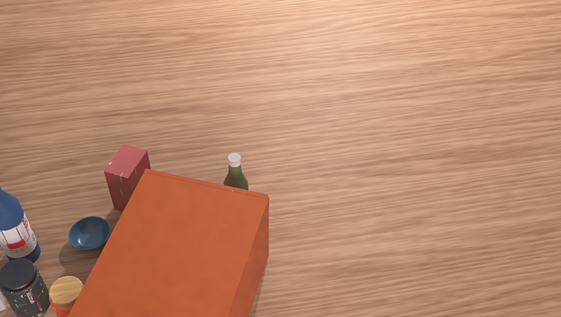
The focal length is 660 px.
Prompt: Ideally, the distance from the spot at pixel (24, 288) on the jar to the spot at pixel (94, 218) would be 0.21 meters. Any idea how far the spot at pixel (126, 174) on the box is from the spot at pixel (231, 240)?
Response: roughly 0.37 meters

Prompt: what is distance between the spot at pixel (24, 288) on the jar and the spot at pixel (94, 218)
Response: roughly 0.29 meters

